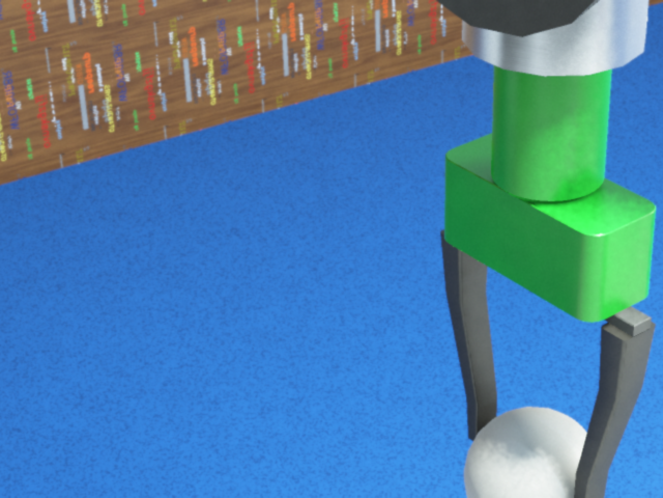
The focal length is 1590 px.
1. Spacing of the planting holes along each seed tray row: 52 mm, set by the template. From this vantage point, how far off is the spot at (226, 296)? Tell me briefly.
Measured from the camera, the spot at (226, 296) is 2989 mm away.
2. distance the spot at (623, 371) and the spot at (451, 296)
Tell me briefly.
Taking depth into account, the spot at (623, 371) and the spot at (451, 296) are 111 mm apart.
